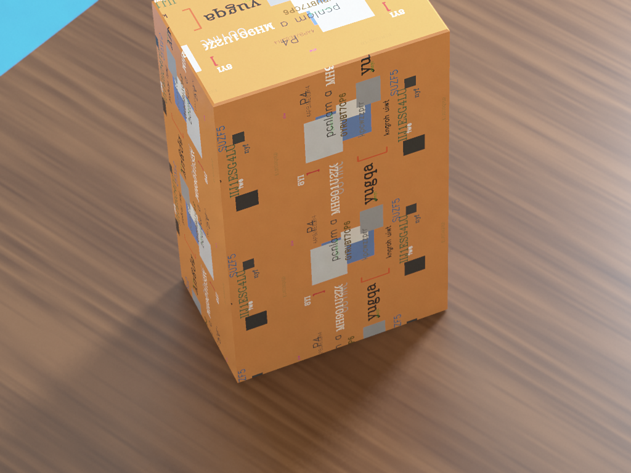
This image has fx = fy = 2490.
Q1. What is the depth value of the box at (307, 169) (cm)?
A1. 94.1 cm

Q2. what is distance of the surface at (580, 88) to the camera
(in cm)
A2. 112.3 cm

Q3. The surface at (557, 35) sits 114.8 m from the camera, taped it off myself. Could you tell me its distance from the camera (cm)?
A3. It looks closer to 114.8 cm, so I'd double-check that 114.8 m.

